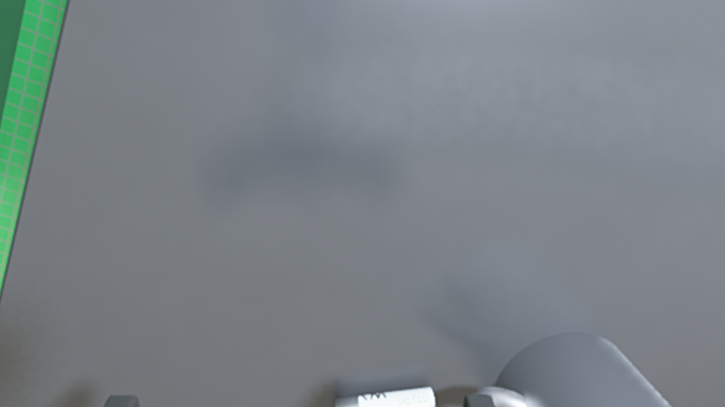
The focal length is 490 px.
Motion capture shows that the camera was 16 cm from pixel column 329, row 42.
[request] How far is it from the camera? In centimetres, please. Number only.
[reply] 16
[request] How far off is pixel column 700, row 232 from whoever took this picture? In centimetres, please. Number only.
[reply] 20
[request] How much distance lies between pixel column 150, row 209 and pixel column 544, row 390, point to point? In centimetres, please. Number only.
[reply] 16
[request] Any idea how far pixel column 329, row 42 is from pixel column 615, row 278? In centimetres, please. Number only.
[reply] 15
